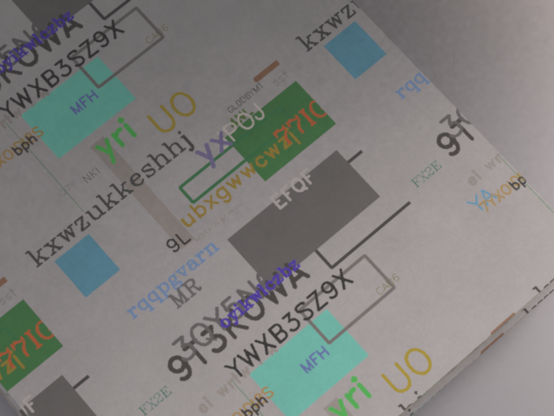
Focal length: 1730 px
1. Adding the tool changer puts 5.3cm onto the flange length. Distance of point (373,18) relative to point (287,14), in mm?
approx. 41 mm
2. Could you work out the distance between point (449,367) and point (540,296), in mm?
approx. 51 mm
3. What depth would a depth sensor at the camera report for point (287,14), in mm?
approx. 573 mm
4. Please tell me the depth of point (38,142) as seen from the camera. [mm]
approx. 557 mm
